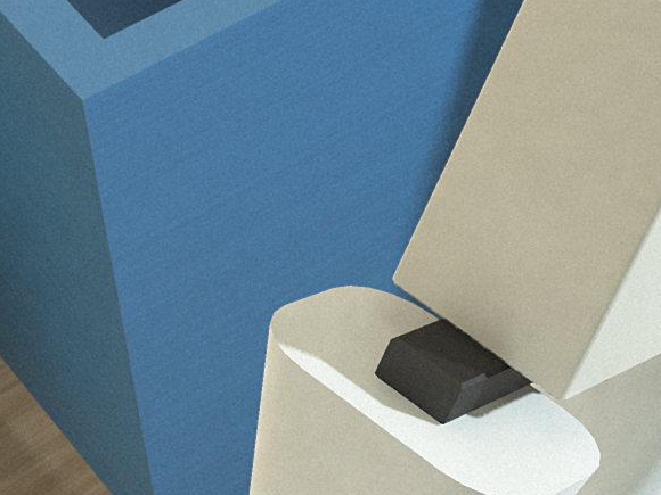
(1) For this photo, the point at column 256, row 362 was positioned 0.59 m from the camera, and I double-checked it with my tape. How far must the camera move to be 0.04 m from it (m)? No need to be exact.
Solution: 0.55 m.
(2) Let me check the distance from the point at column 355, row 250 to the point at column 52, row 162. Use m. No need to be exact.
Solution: Roughly 0.08 m.
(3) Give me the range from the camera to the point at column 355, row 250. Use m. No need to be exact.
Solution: Roughly 0.59 m.
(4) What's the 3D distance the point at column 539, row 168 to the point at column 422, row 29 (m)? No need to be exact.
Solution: Roughly 0.28 m.
